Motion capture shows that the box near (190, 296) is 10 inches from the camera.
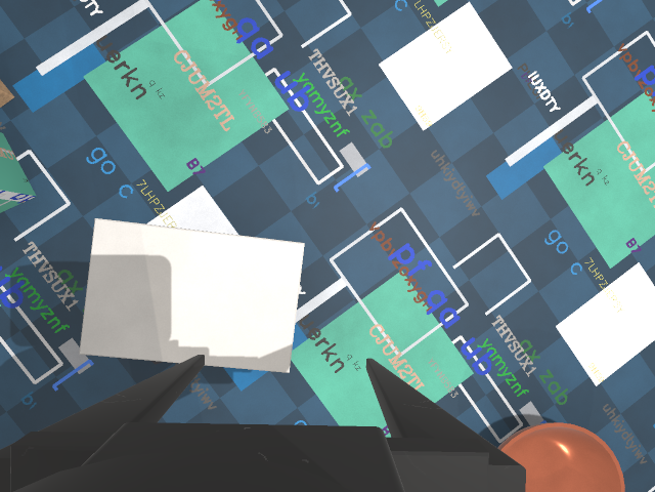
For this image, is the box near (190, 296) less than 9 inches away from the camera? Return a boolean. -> False
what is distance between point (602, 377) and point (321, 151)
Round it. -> 13 inches.
